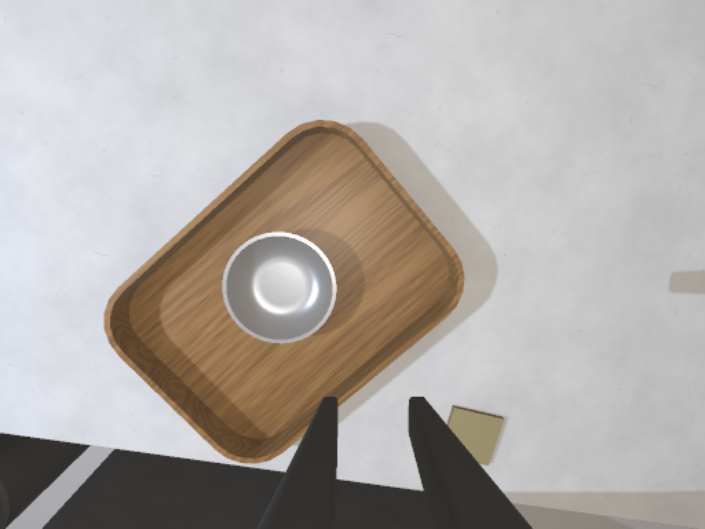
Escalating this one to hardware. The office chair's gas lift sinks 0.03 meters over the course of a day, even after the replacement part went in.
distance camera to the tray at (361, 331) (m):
0.337
